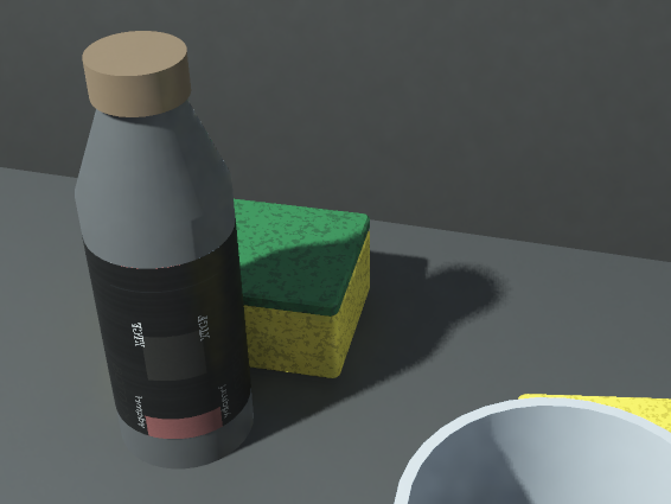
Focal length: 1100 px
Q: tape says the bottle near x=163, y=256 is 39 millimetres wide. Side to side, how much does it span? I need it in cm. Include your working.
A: True span ~ 3.9 cm (as stated)
No estimate is needed, so the answer is 3.9 cm.
